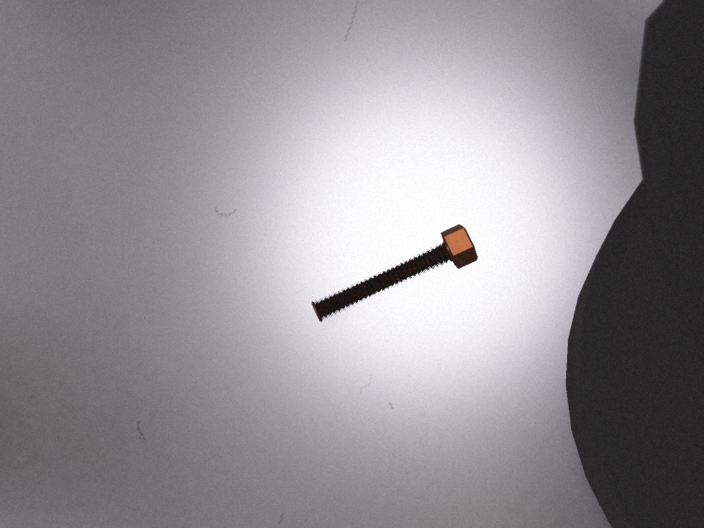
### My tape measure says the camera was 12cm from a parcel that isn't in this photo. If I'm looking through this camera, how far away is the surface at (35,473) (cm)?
21.8cm

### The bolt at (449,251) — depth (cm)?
21.3cm

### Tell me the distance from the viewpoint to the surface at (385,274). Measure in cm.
21.4cm

